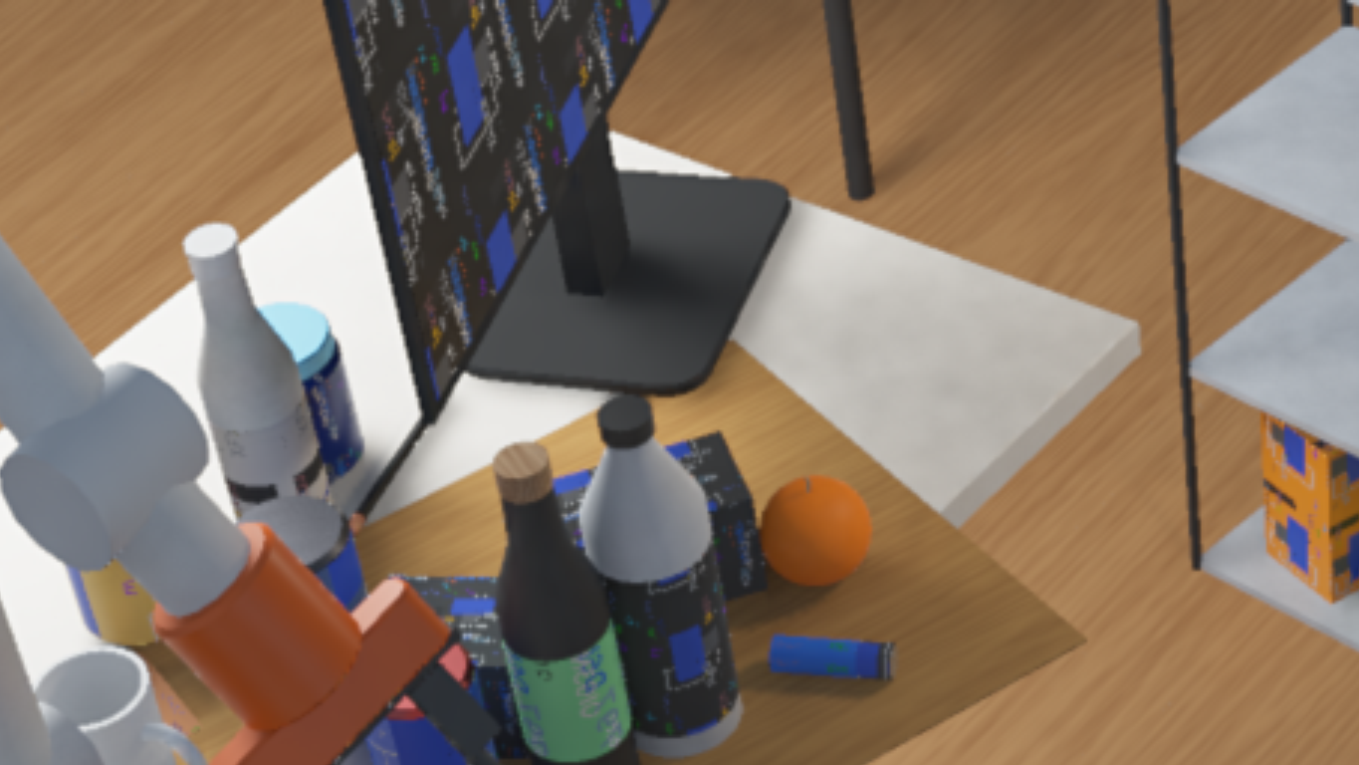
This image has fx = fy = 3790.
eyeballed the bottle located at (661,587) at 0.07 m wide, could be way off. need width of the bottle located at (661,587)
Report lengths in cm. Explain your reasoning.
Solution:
Distance from the camera ≈ 204.2 cm
Endpoints: (603, 584), (715, 564)
Size in pixels = √((715 - 603)² + (584 - 564)²) = 114 px
Actual size = distance from the camera · size in pixels / focal length = 204.2 · 114 / 3790 = 6.1 cm
